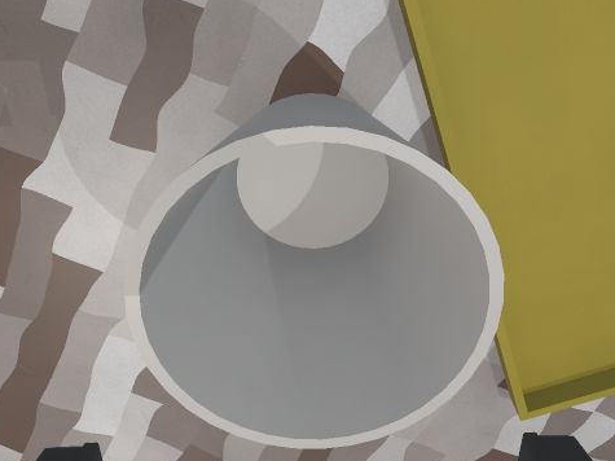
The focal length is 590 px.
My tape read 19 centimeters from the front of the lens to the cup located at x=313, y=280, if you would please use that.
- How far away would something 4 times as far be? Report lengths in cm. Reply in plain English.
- That comes to 76 centimeters.
